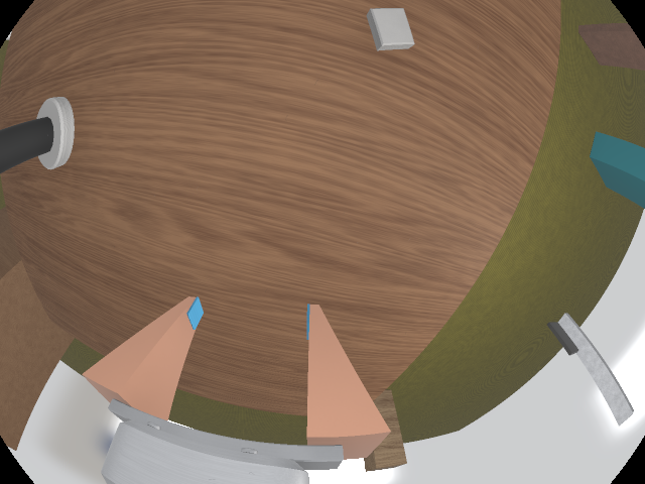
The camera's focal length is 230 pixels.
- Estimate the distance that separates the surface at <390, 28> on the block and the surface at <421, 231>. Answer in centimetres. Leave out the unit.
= 18.1
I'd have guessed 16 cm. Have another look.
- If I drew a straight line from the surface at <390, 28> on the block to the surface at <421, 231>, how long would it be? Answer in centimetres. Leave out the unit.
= 18.1
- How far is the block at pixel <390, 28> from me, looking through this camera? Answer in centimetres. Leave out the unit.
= 11.4
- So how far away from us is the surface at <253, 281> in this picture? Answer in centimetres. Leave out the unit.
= 23.5
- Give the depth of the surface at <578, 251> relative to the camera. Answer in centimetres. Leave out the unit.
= 110.6
